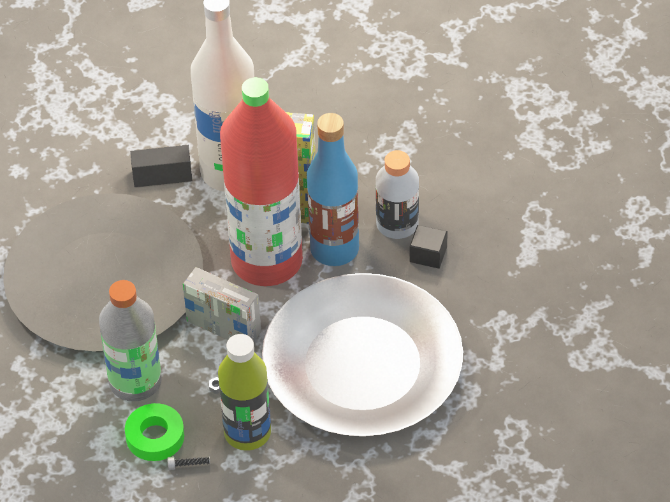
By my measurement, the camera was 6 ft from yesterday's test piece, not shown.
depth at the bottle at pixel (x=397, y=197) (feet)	9.9
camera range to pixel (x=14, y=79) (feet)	10.7
